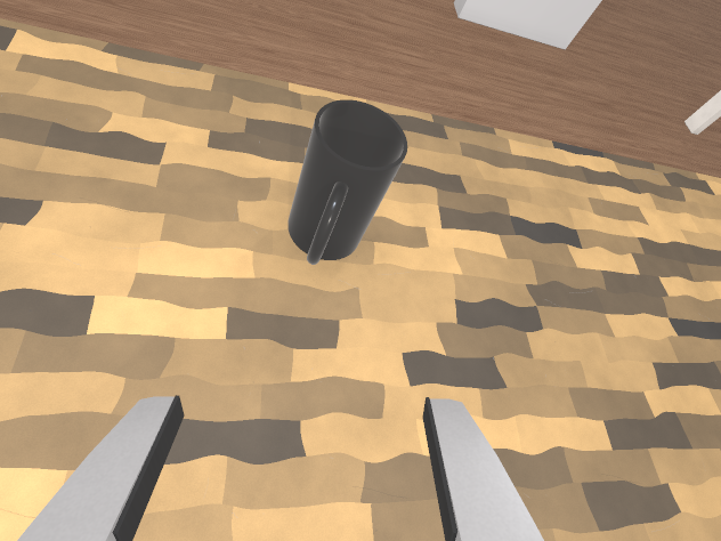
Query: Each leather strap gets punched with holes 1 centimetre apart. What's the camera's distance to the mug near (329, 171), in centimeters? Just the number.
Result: 28.5
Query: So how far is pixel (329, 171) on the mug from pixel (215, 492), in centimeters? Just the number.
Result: 21.3
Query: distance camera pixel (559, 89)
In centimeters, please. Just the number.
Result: 214.3
